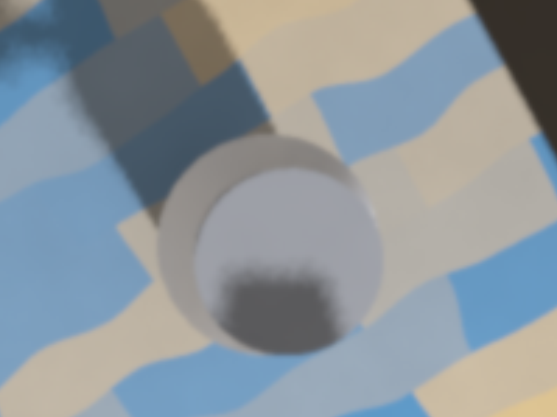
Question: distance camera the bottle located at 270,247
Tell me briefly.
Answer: Estimated at 5 in.

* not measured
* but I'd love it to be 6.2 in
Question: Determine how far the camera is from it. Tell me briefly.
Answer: About 5 in from the camera.

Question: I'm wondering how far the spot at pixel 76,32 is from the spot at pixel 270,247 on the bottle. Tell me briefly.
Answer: Roughly 5.4 in in a straight line.

